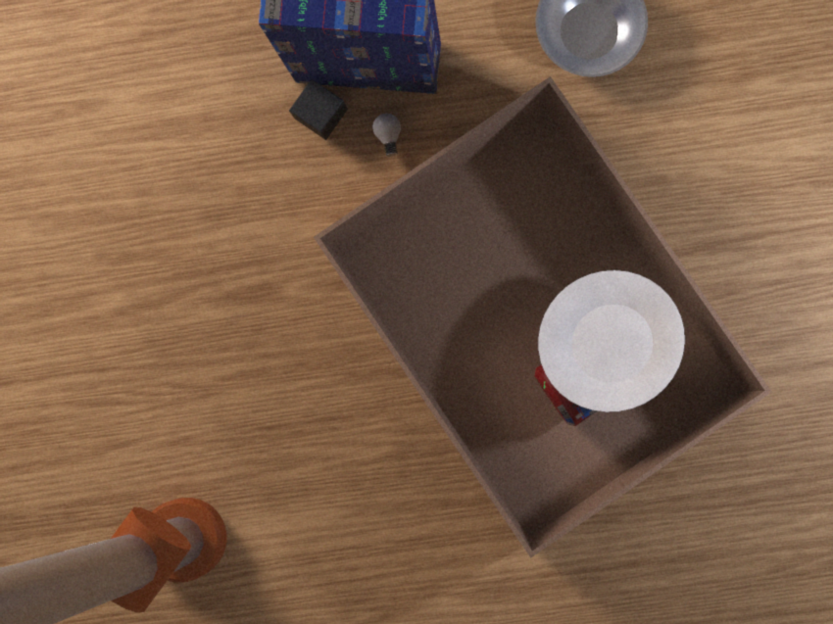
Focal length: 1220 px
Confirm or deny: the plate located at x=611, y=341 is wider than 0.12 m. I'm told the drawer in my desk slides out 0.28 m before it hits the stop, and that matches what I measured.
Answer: yep
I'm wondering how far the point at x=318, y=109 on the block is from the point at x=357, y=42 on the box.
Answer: approx. 0.16 m
